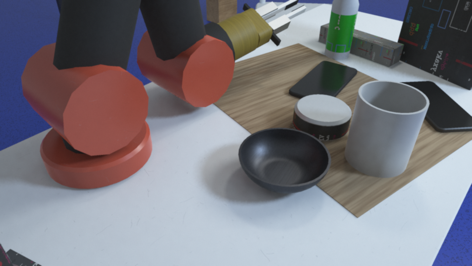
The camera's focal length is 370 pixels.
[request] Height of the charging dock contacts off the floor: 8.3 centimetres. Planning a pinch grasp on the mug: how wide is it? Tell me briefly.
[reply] Close to 7.9 centimetres.
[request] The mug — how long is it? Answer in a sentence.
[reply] It comes to about 12.8 centimetres.
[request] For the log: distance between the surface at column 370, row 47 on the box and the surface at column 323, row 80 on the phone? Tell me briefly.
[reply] Somewhere around 16.2 centimetres.
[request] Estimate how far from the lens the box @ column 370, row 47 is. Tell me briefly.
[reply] 75.7 centimetres or so.
